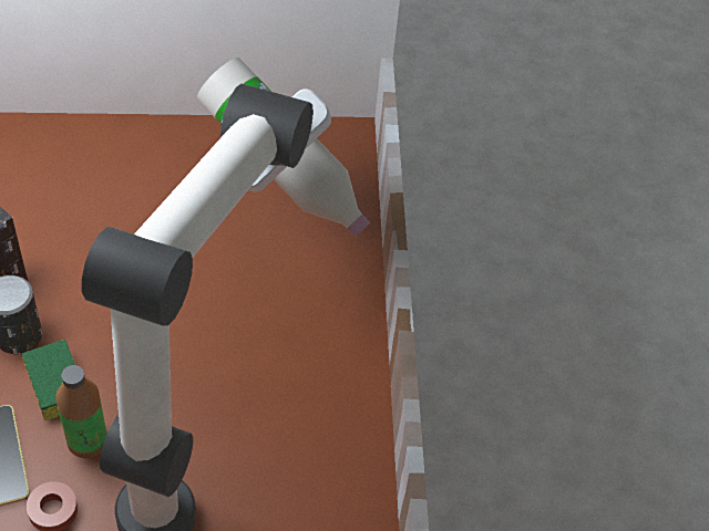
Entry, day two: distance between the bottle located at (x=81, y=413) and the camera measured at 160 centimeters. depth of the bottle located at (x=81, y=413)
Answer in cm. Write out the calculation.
Depth ≈ 160.0 cm, as given
No estimate is needed, so the answer is 160.0 cm.
